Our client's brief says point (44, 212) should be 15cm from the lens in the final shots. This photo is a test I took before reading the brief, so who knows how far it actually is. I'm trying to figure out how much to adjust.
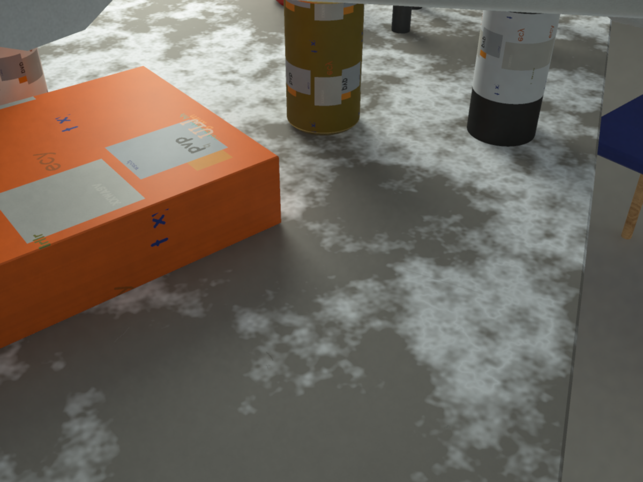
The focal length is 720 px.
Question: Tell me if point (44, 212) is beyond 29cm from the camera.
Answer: Yes.

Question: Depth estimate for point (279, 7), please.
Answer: Approximately 89cm.

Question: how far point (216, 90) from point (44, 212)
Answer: Approximately 30cm.

